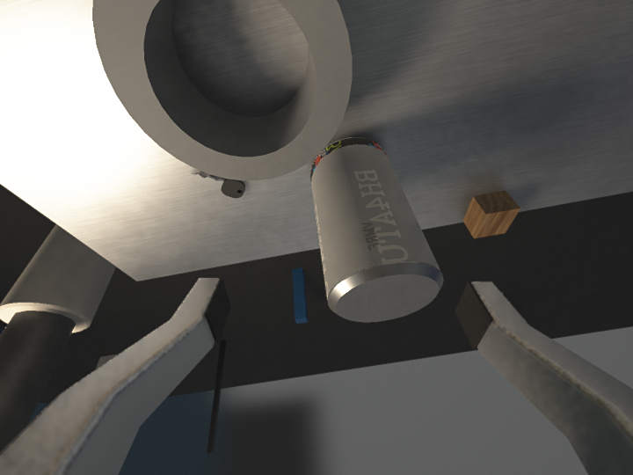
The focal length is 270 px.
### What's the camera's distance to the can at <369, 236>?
14.1cm

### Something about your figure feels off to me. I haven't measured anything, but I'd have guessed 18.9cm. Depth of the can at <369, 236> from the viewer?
14.1cm

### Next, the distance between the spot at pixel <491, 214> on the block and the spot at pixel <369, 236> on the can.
17.8cm

